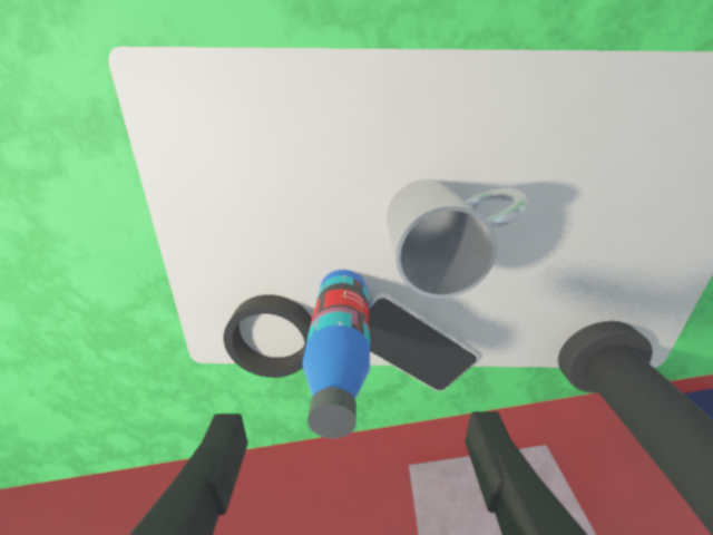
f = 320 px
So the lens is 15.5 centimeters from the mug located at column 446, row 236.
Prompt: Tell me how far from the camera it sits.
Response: No need to estimate: it's 15.5 centimeters.

